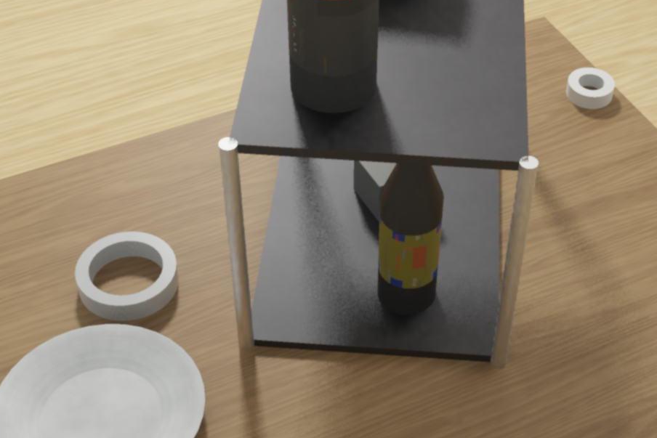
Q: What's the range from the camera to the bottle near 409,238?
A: Somewhere near 111.8 centimetres.
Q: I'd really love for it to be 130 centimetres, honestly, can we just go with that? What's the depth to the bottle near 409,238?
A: About 111.8 centimetres from the camera.
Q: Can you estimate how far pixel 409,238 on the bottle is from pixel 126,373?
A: Just about 30.4 centimetres.
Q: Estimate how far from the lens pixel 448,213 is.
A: Around 129.8 centimetres.
